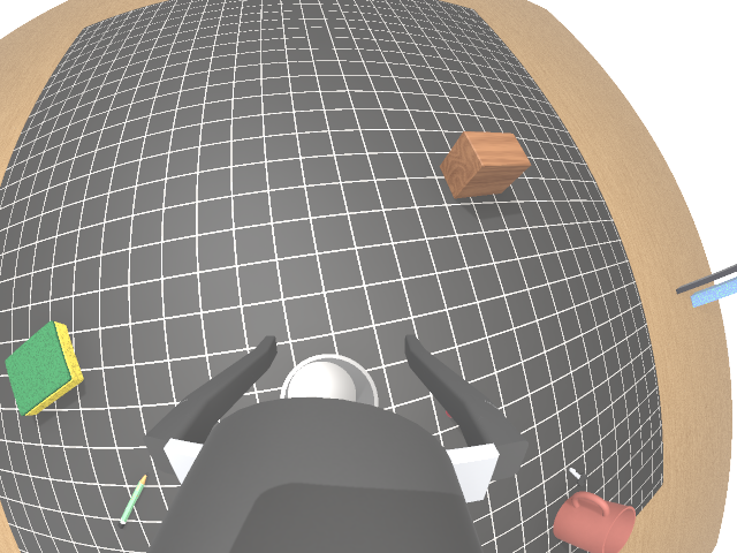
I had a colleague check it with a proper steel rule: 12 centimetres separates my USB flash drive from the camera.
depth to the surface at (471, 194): 40.4 centimetres
